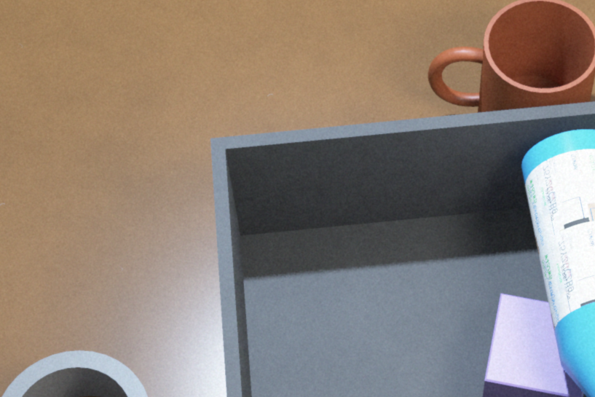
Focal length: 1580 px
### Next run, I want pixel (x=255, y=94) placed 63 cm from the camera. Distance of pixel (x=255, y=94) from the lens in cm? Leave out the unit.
116.1

